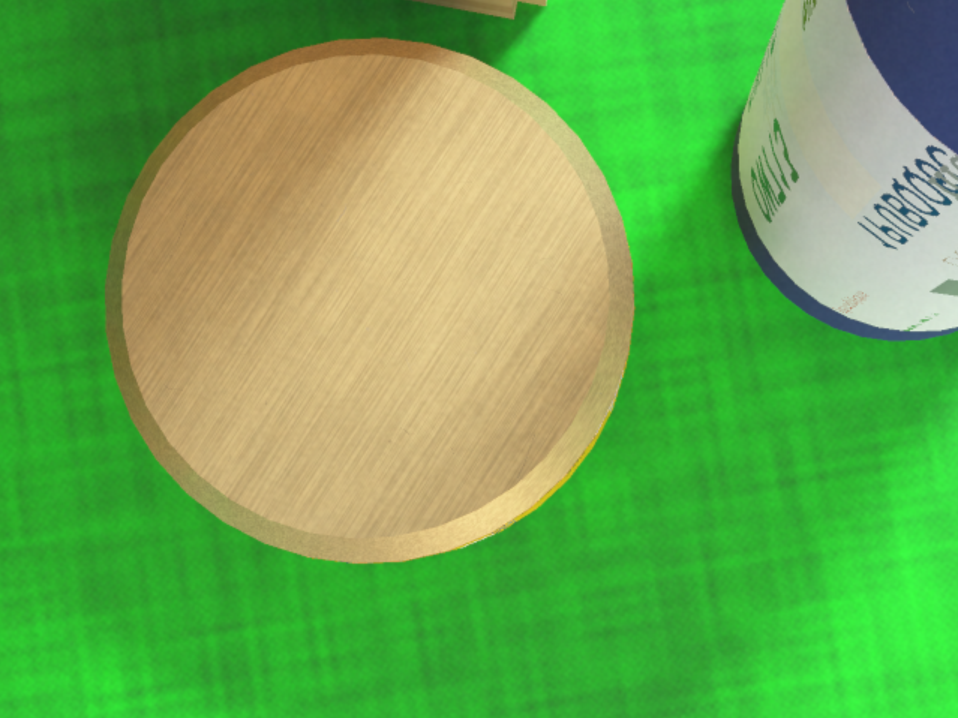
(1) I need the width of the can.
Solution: My estimate is 8.4 cm.
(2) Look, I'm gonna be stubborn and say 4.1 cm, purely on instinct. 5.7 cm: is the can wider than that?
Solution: Yep.
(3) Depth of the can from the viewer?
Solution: The depth is 23 cm.
